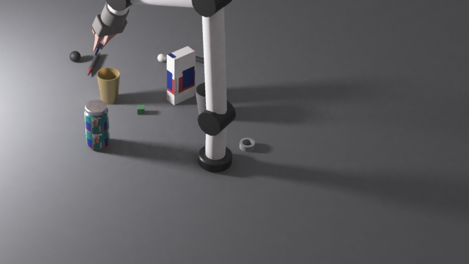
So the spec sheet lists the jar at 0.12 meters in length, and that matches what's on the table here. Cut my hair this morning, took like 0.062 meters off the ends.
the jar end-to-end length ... 0.12 meters
